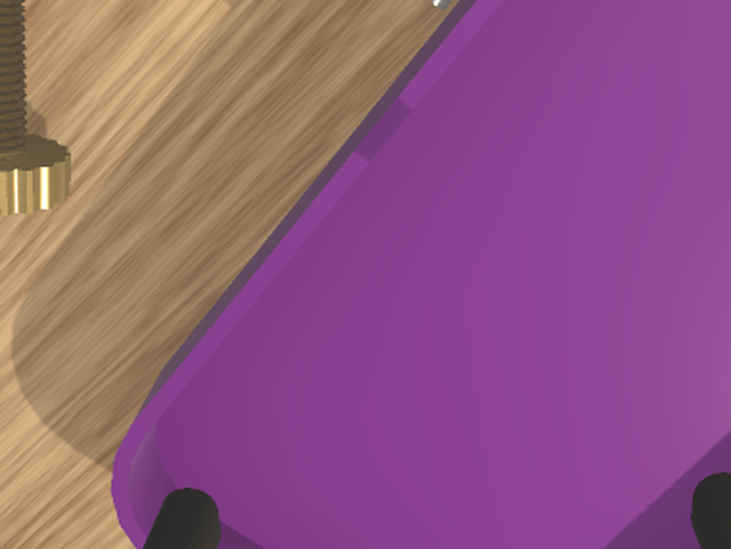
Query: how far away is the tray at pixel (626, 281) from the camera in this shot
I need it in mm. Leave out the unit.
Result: 217
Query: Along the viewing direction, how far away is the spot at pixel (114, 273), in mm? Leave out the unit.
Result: 228
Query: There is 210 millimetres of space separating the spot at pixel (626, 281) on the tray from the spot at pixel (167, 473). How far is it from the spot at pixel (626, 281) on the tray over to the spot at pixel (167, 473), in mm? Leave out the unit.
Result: 210
